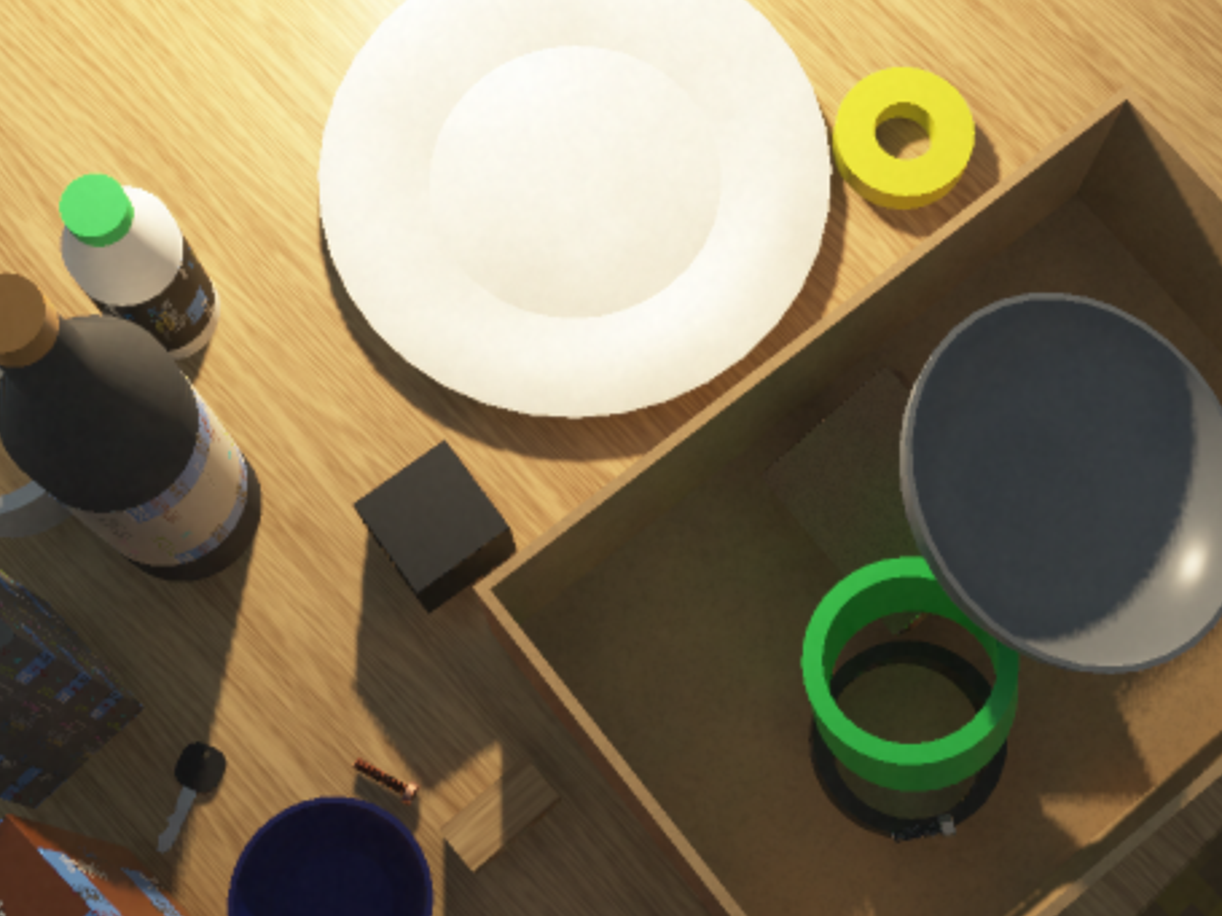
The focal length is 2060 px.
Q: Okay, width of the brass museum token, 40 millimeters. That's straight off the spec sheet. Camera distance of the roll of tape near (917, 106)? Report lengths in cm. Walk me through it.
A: Physical span ≈ 7.1 cm
Edges: (833, 138), (973, 138)
Span in pixels = 973 − 833 = 140 px
Depth = focal length × physical span / span in pixels = 2060 × 7.1 / 140 = 104.5 cm
